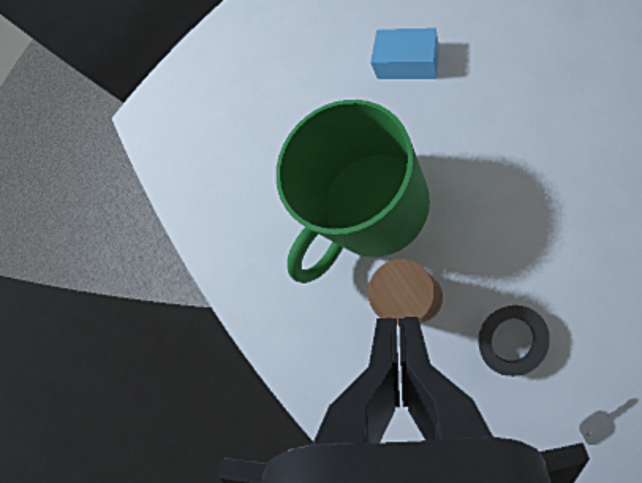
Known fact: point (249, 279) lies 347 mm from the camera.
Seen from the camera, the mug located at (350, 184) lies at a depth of 323 mm.
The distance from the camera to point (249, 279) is 347 mm.
